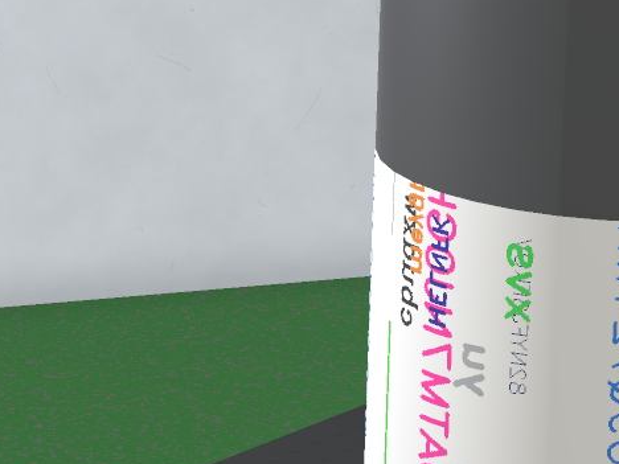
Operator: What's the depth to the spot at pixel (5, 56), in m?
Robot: 3.557 metres
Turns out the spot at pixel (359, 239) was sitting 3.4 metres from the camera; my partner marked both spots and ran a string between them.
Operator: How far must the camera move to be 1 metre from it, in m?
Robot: 2.4 metres
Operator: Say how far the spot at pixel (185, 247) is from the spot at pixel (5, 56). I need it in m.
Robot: 0.19 metres
